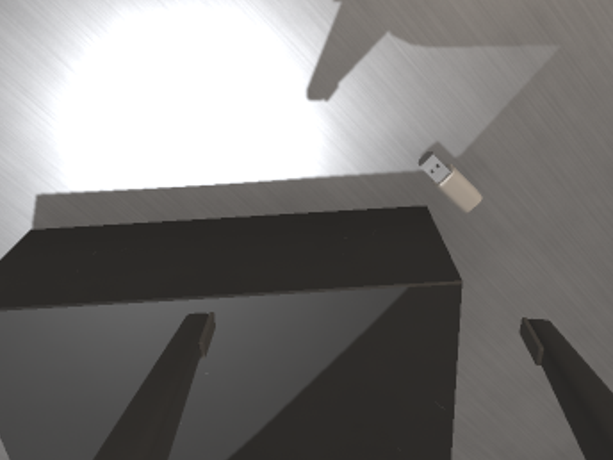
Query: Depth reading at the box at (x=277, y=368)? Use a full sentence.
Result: Seen from the camera, the box at (x=277, y=368) lies at a depth of 21.5cm.
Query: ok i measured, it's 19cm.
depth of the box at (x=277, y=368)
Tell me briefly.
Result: The box at (x=277, y=368) sits 19cm from the camera.
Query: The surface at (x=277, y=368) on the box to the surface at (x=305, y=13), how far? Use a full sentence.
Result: The vector from the surface at (x=277, y=368) on the box to the surface at (x=305, y=13) has a length of 12.6cm.
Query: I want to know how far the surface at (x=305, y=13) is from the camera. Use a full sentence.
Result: The surface at (x=305, y=13) has a depth from the camera of 19.4cm.
